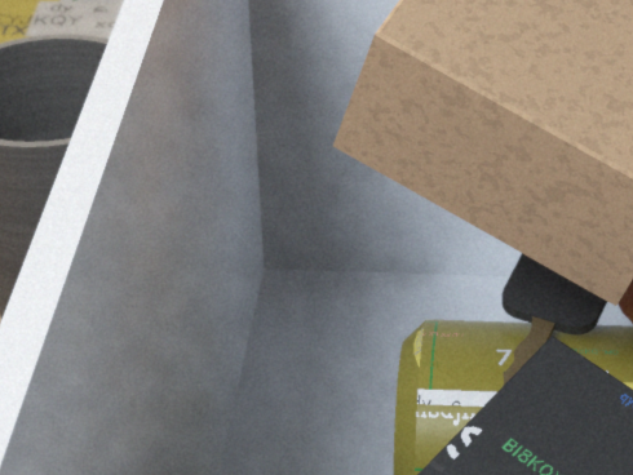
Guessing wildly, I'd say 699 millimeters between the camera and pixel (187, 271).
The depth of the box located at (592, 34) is 496 millimeters.
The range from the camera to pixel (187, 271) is 574 millimeters.
